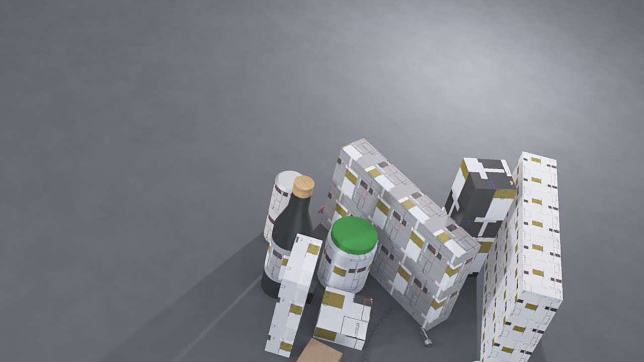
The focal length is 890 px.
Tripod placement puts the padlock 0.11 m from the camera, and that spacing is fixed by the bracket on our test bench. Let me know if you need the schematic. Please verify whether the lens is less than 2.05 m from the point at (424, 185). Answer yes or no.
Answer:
Yes.
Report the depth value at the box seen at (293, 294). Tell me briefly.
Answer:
1.25 m from the camera.
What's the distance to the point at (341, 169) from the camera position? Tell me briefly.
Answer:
The camera is 1.47 m from the point at (341, 169).
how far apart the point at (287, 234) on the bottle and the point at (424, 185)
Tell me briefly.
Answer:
That's roughly 0.45 m.
